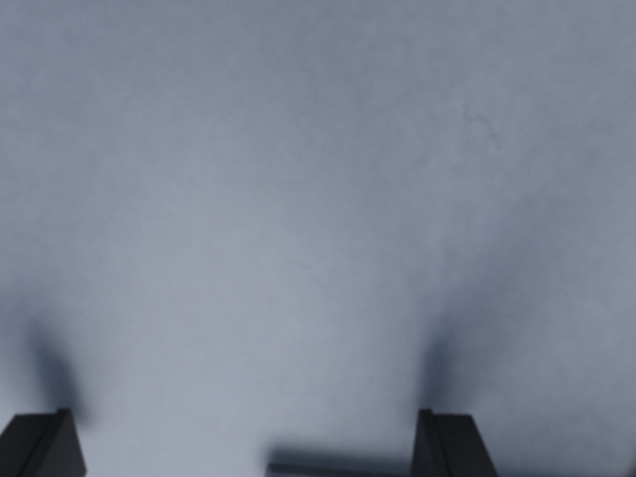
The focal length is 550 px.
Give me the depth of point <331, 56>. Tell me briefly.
Point <331, 56> is at a depth of 7.2 centimetres.
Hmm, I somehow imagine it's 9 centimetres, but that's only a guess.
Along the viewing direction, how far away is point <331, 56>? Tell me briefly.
The depth of point <331, 56> is 7.2 centimetres.
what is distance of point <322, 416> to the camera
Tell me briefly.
Seen from the camera, point <322, 416> lies at a depth of 10.2 centimetres.
